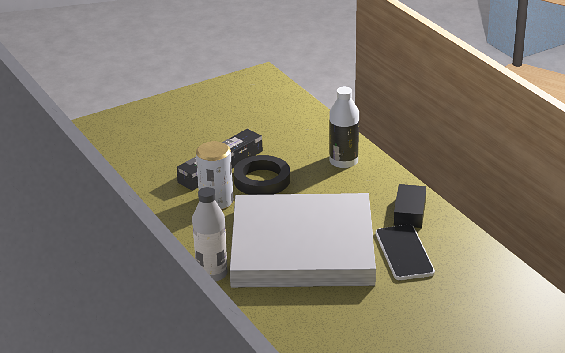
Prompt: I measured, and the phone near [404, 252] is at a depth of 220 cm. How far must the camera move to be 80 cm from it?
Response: 140 cm

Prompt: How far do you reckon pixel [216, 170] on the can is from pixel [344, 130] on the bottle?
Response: 28 cm

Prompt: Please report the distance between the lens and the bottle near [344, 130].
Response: 241 cm

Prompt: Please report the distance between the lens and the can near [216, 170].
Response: 228 cm

